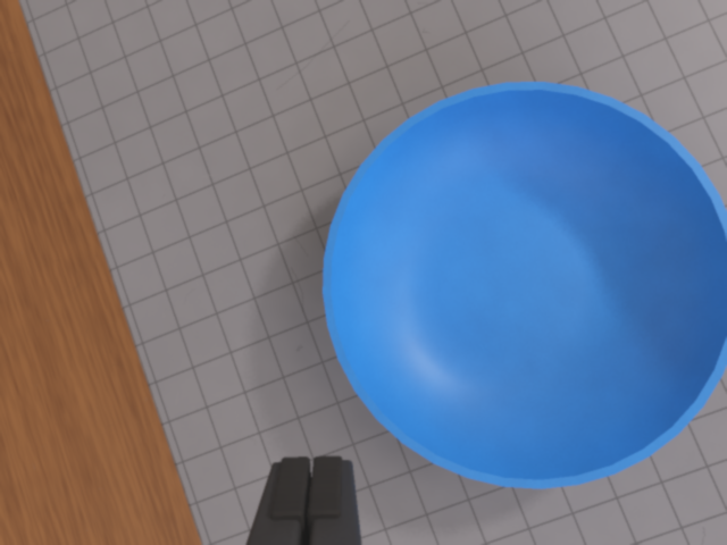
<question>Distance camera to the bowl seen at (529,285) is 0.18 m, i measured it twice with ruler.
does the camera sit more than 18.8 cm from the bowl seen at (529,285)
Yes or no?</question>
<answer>No</answer>
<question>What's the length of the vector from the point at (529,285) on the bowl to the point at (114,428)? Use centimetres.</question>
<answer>86.2 cm</answer>
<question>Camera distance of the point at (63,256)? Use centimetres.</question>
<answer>87.8 cm</answer>
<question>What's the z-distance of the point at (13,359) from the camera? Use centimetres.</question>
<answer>87.5 cm</answer>
